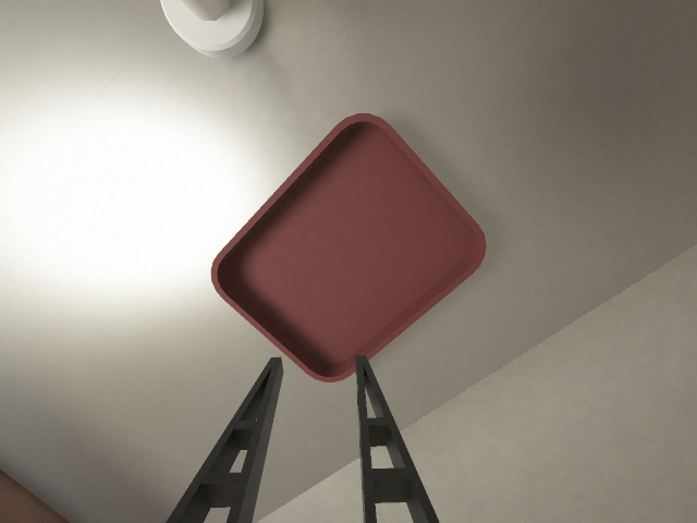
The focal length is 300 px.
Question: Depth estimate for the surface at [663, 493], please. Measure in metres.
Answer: 1.225 metres

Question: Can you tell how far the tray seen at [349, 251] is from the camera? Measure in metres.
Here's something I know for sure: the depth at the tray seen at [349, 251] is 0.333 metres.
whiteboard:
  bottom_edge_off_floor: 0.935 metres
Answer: 0.333 metres

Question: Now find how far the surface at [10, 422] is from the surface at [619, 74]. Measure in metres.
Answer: 0.849 metres

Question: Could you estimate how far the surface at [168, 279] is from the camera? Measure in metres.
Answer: 0.354 metres

